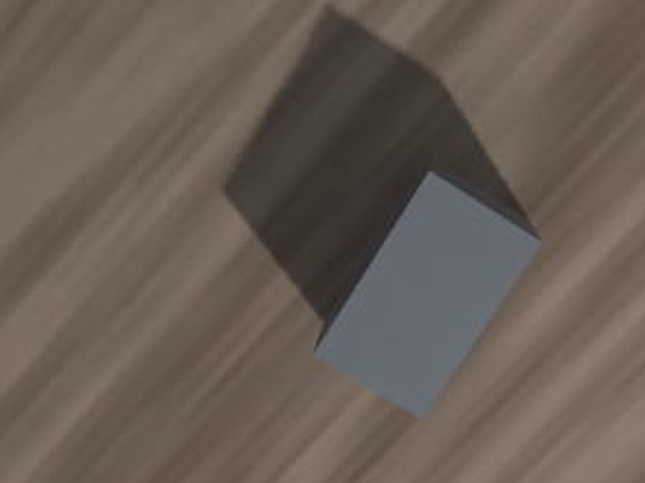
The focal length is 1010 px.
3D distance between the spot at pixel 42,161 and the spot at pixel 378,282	3 inches
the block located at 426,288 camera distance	7 inches
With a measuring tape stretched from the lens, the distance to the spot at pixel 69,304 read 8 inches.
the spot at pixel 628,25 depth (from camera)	7 inches
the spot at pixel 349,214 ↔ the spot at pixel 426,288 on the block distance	1 inch
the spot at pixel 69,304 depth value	8 inches
